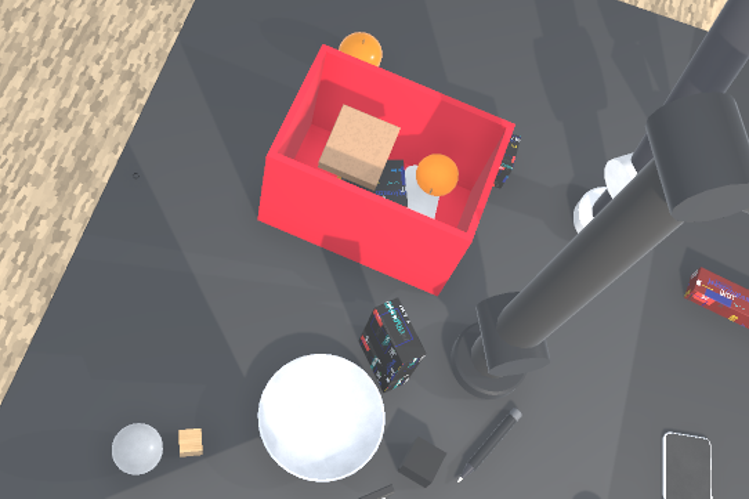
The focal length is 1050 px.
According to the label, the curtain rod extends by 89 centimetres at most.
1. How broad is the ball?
Around 7 centimetres across.
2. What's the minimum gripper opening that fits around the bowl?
18 centimetres
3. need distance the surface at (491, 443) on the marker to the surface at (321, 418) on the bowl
Looks like 25 centimetres.
